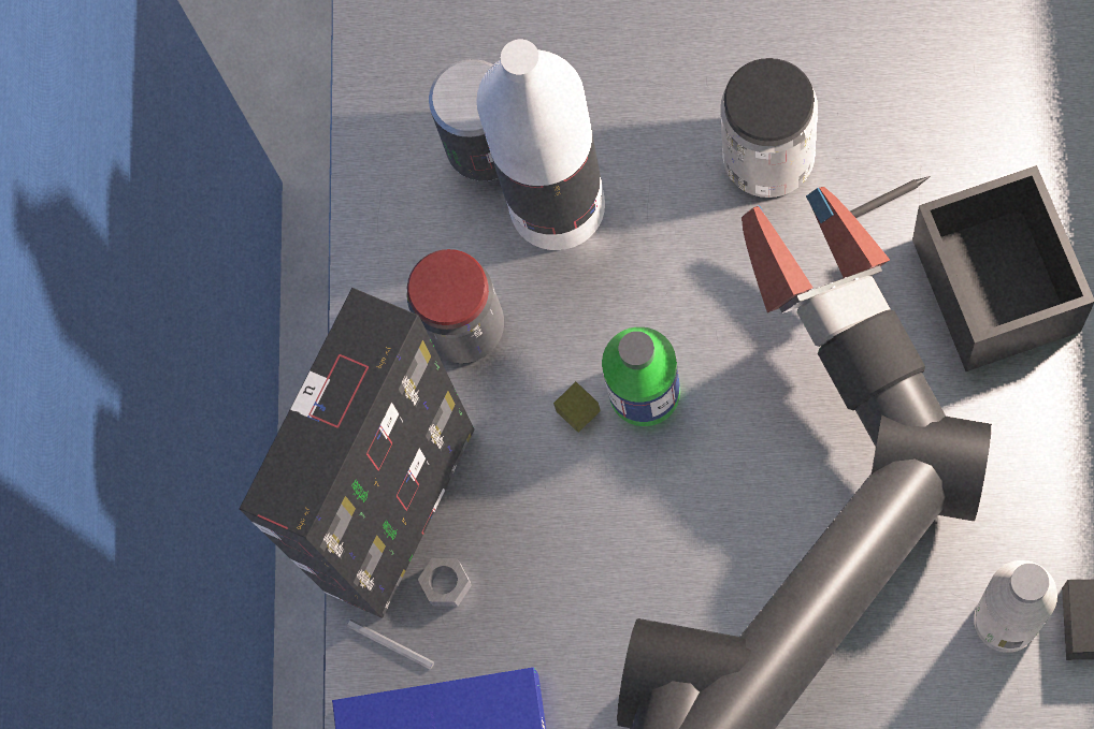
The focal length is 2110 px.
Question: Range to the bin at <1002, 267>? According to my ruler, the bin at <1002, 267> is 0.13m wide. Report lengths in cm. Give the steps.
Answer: Actual span = 13.0 cm, as given
Edges: (934, 295), (1069, 240)
Span in pixels = √((1069 - 934)² + (295 - 240)²) = 146 px
Distance = focal length · actual span / span in pixels = 2110 · 13.0 / 146 = 187.9 cm
